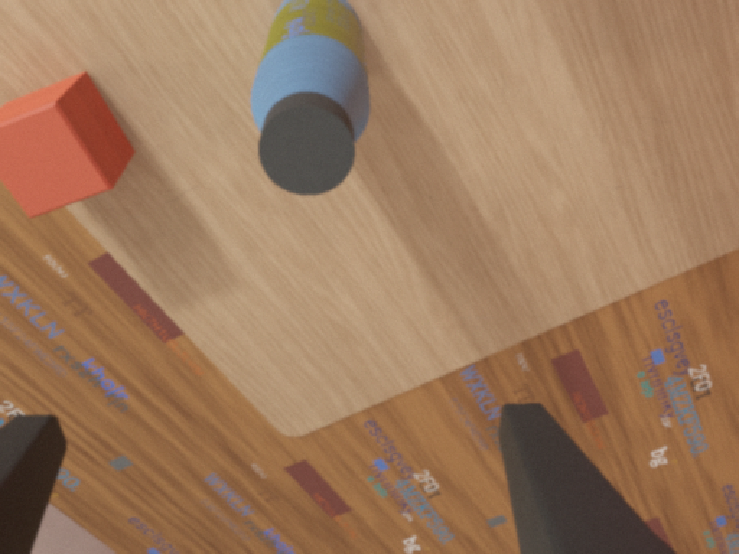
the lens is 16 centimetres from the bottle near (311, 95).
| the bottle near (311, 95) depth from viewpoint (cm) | 16 |
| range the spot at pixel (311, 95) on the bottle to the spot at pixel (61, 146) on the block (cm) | 11.8 |
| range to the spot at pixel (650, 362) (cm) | 35.1 |
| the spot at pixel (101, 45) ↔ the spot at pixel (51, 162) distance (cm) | 4.9 |
